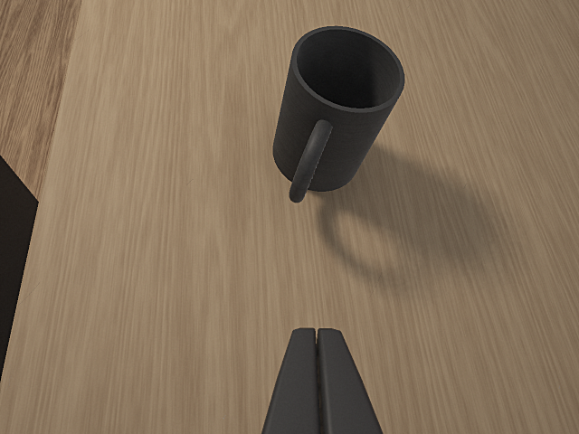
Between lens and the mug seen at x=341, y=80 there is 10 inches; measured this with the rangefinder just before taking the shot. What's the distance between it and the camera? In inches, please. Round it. 10 inches, as you mentioned.
